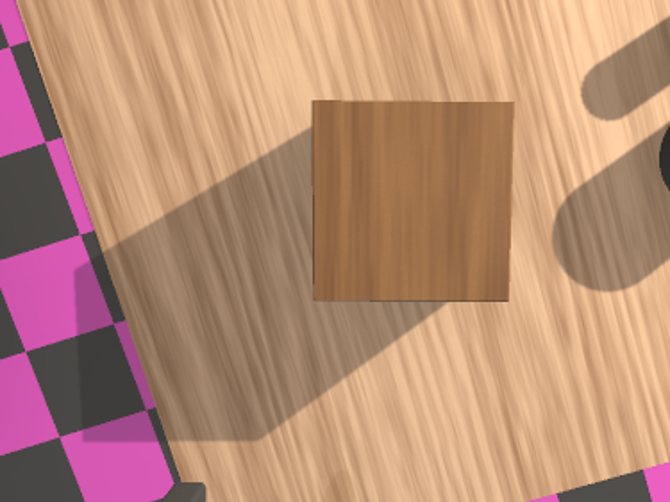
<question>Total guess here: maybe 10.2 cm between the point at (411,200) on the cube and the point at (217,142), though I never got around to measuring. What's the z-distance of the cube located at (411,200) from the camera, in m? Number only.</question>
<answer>0.192</answer>
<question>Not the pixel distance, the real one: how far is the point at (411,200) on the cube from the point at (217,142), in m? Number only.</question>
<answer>0.082</answer>
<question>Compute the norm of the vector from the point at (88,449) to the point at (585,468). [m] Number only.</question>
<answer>0.171</answer>
